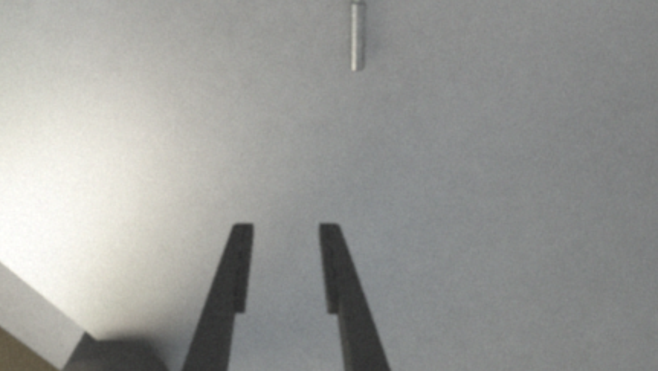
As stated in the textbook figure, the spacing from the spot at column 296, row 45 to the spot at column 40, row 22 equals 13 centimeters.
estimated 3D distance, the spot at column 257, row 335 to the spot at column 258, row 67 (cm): 21.1
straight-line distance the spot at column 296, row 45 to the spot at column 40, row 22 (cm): 13
